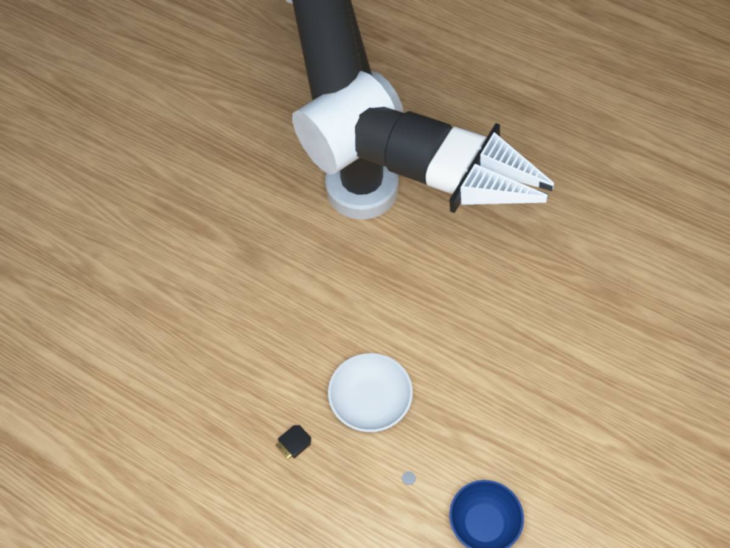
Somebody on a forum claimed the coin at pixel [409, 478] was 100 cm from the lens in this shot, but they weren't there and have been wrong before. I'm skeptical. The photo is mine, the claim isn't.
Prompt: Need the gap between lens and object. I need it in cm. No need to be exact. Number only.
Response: 122

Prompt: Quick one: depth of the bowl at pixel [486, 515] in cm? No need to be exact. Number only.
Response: 119

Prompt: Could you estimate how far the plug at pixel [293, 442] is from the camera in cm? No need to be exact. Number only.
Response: 124

